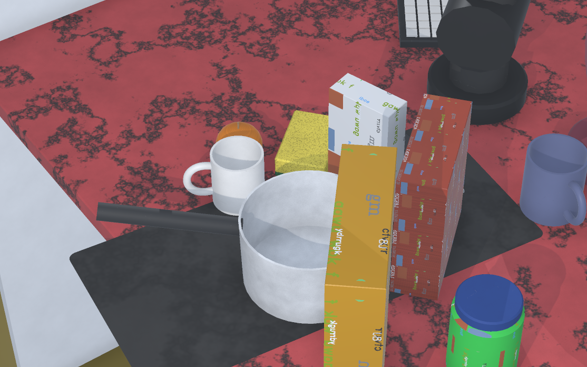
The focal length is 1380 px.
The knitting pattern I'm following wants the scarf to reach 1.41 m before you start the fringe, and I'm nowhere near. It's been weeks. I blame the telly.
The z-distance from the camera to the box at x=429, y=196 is 1.56 m.
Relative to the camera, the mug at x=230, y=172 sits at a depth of 1.73 m.
